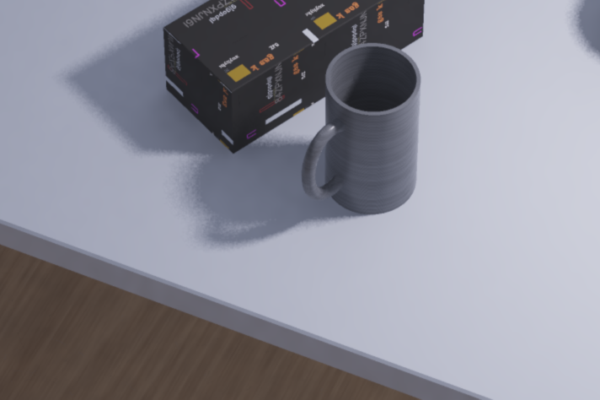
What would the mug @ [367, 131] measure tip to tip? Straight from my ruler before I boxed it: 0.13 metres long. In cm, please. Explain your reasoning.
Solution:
Actual span = 13.0 cm (as stated)
Answer: 13.0 cm
